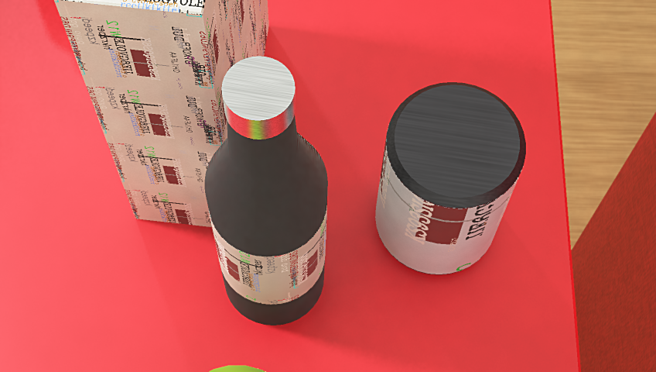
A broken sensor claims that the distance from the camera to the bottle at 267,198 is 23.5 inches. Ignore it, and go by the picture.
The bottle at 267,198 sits 19.8 inches from the camera.
